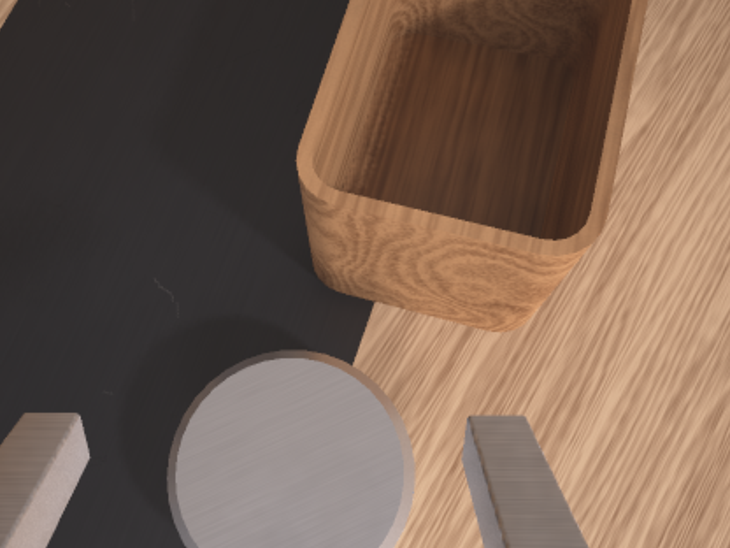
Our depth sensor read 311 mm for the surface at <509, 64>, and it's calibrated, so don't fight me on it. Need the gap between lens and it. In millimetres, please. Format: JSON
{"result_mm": 311}
